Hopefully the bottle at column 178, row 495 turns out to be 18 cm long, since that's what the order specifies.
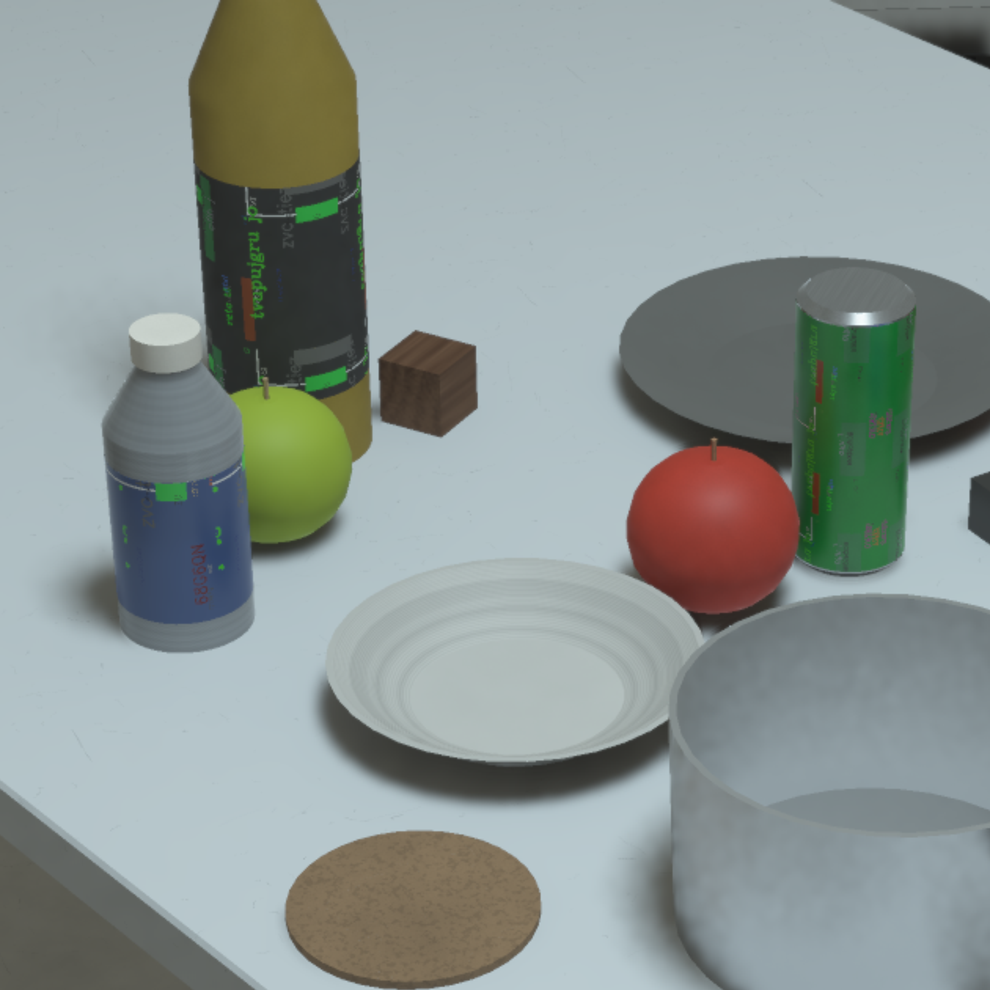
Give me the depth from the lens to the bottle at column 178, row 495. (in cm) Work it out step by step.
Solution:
Real size ≈ 15.0 cm
Edges: (162, 313), (190, 651)
Size in the image = √((190 - 162)² + (651 - 313)²) = 339 px
Focal length ≈ 3600 px
Distance = focal length × real size / size in the image = 3600 × 15.0 / 339 = 159.3 cm
